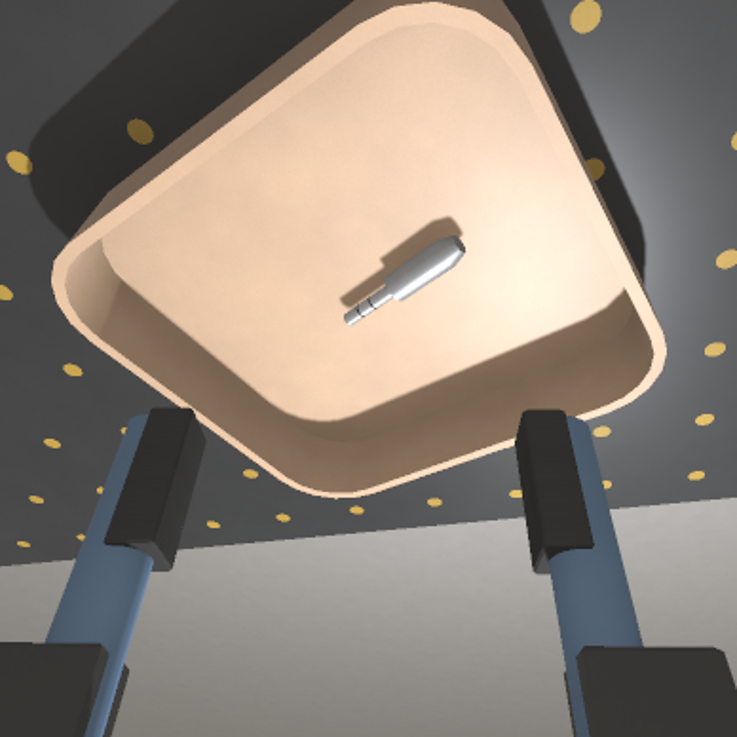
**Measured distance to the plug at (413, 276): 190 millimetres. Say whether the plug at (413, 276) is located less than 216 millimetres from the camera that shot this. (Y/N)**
Y

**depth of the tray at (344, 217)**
188 millimetres

